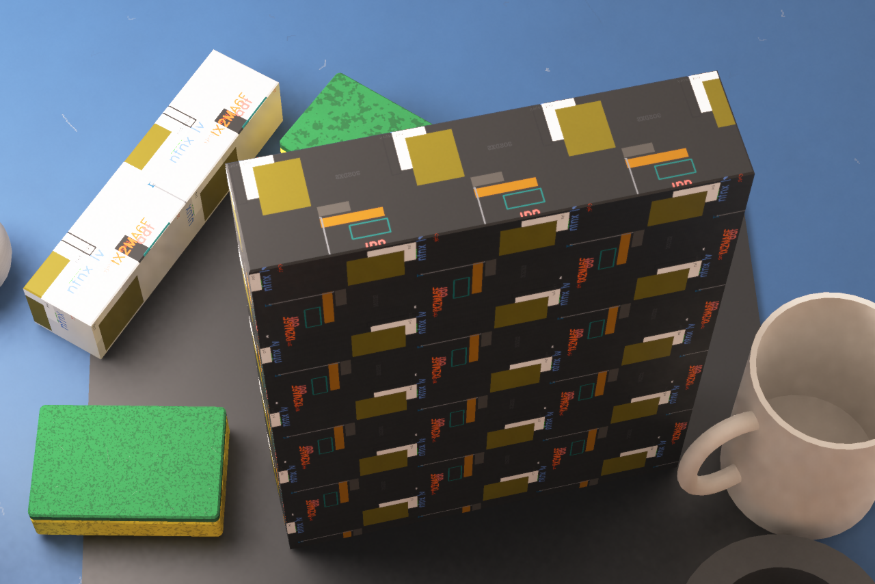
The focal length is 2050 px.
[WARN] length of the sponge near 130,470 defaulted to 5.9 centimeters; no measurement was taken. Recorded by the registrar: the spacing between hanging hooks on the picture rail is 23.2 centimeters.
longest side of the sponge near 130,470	9.9 centimeters
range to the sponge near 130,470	104.6 centimeters
